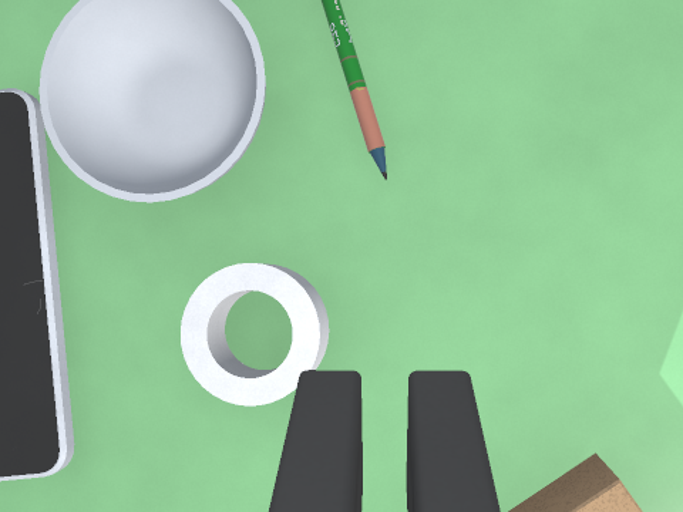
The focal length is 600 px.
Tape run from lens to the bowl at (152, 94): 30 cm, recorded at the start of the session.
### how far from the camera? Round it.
30 cm

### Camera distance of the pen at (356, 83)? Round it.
approx. 28 cm

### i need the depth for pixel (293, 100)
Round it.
approx. 29 cm

